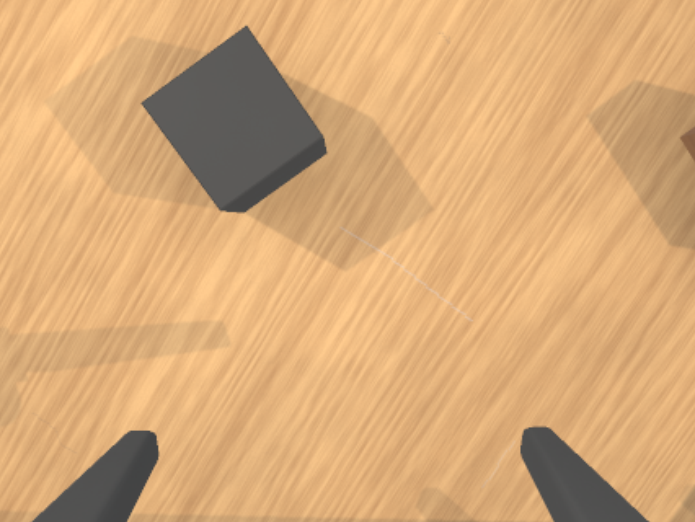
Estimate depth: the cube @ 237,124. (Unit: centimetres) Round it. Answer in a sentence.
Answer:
In camera coordinates, the cube @ 237,124 has a depth of 16cm.
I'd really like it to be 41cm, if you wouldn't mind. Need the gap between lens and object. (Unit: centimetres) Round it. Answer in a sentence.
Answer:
The z-distance from the camera to the cube @ 237,124 is 16cm.
